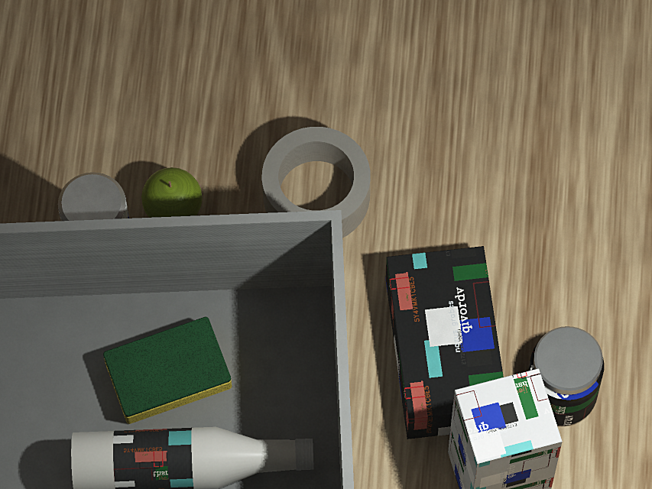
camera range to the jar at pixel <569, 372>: 261 cm
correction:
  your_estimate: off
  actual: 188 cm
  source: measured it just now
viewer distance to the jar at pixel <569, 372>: 188 cm
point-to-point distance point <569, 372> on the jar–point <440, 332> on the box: 10 cm
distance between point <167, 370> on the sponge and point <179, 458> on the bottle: 8 cm
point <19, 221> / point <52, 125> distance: 8 cm
